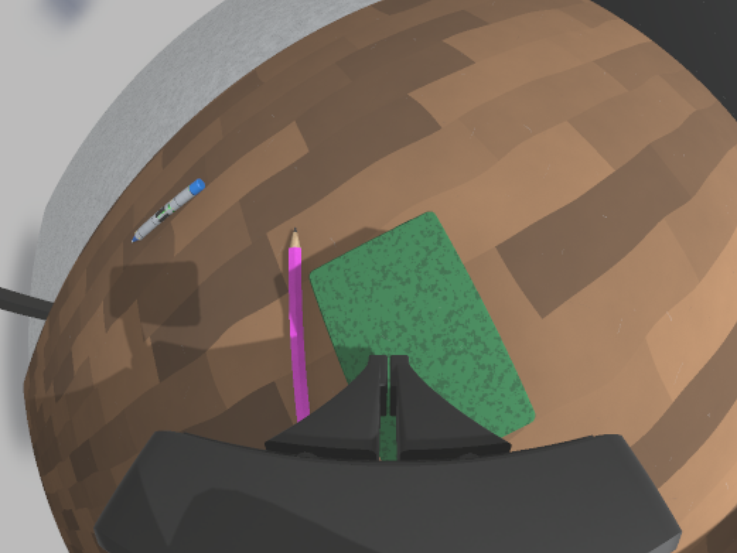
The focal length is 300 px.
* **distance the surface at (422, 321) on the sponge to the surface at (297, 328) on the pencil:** 81 mm
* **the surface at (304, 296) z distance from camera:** 183 mm
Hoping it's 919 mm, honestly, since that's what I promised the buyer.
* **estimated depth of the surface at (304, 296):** 183 mm
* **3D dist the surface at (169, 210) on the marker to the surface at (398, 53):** 259 mm
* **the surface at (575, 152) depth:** 152 mm
